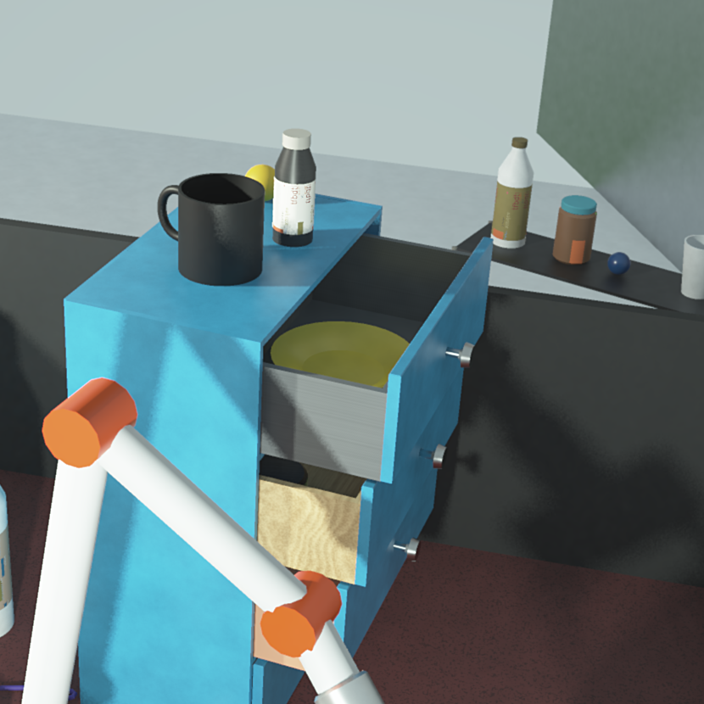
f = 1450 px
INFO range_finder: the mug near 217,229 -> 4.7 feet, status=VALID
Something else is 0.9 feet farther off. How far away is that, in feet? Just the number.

5.6

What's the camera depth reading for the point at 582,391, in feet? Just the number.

6

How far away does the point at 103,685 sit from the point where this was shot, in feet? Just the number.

5.3

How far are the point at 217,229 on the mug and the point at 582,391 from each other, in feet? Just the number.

2

